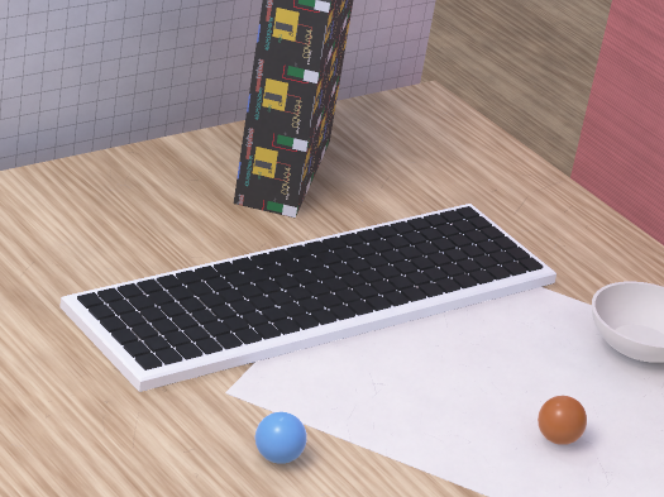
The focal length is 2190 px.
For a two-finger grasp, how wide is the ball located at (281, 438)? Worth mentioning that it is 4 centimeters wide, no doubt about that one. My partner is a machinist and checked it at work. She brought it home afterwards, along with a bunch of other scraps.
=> 4 centimeters
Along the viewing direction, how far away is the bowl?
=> That's 202 centimeters.
